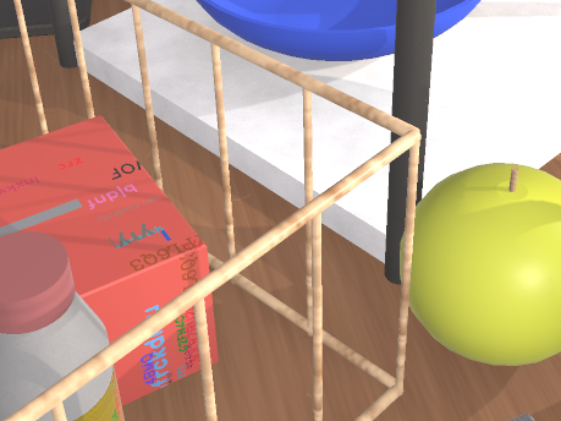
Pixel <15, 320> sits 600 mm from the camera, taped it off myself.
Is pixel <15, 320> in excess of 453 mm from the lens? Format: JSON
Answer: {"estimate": true}
